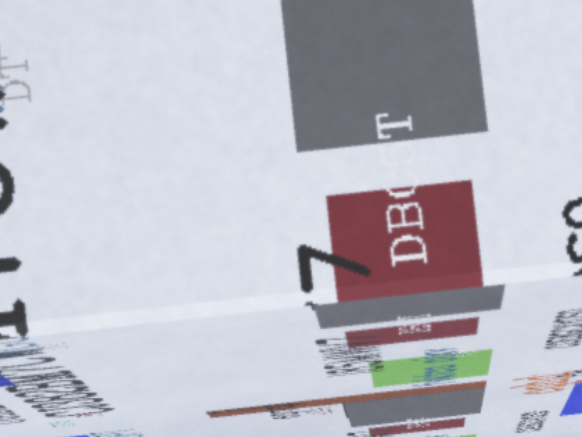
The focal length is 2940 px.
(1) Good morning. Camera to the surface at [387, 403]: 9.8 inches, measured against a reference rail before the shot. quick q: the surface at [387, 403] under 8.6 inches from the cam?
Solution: nope
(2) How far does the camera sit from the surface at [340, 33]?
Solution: around 7.2 inches
